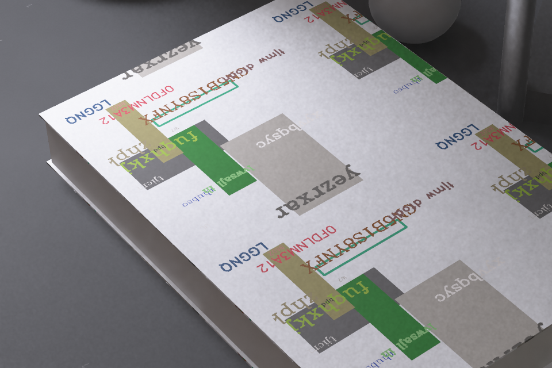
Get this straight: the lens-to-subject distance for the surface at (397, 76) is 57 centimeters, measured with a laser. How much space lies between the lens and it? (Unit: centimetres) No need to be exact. 57
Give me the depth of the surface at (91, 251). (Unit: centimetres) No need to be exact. 54
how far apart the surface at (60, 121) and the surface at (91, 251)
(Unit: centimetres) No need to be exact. 5
